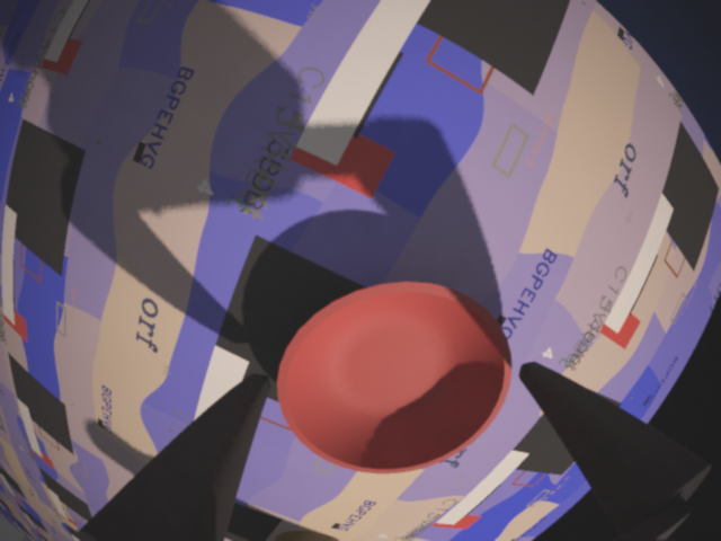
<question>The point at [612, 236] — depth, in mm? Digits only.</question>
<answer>114</answer>
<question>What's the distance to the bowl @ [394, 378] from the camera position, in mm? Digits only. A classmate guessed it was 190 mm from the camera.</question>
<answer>122</answer>
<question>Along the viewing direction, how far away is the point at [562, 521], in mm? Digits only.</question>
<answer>351</answer>
